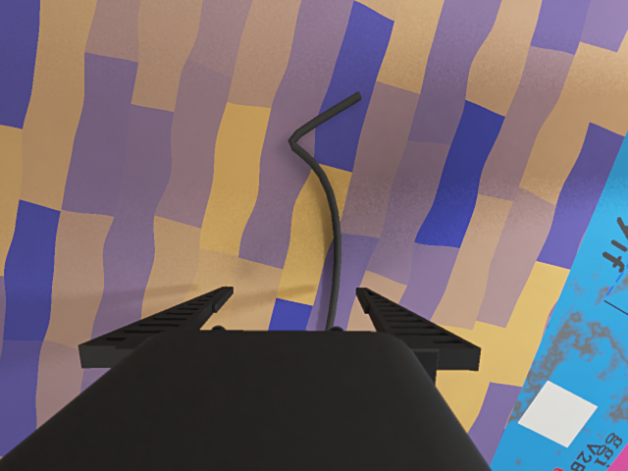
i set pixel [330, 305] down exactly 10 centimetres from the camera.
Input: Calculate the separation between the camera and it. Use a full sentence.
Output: Measured from the camera, pixel [330, 305] is 10 centimetres away.
